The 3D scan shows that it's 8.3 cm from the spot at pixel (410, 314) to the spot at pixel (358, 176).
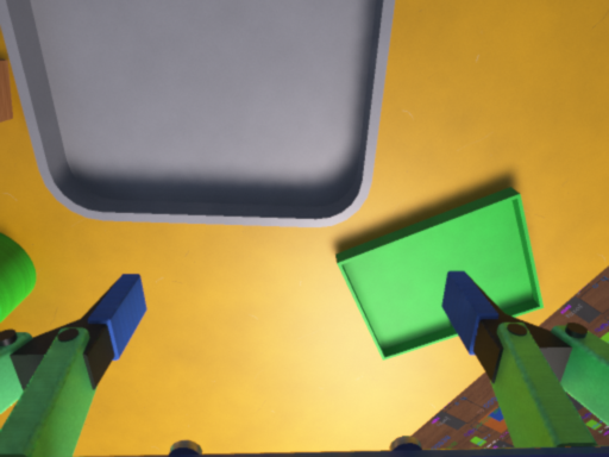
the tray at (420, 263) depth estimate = 19.1 cm.
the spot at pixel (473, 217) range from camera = 18 cm.
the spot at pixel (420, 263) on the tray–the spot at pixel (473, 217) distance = 3.2 cm.
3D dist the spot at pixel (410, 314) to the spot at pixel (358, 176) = 8.3 cm.
